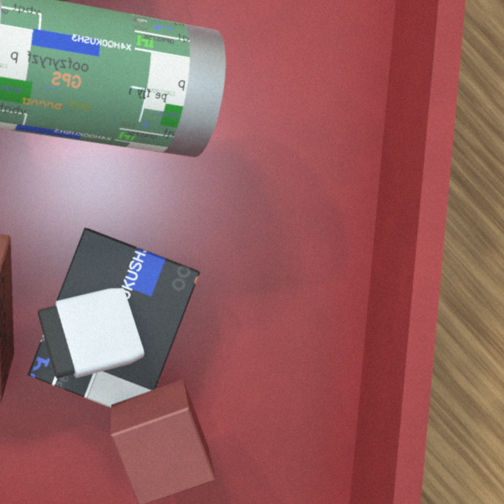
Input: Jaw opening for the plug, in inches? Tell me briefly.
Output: Around 1.6 in, I'd say.
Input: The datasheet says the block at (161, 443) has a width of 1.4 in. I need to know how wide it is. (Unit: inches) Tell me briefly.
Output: 1.4 in
